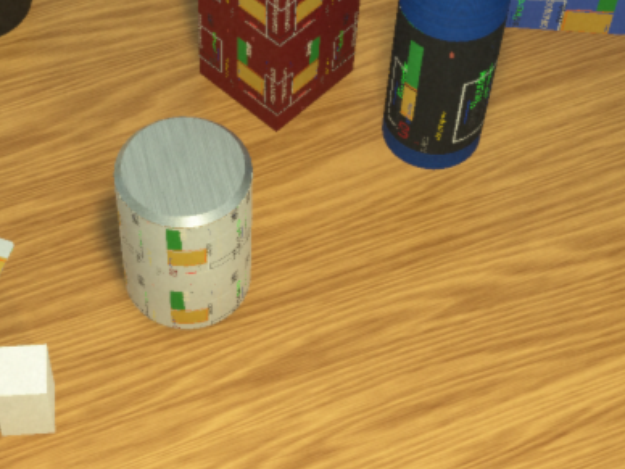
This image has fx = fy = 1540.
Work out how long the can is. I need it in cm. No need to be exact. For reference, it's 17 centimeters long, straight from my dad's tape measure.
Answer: 17 centimeters
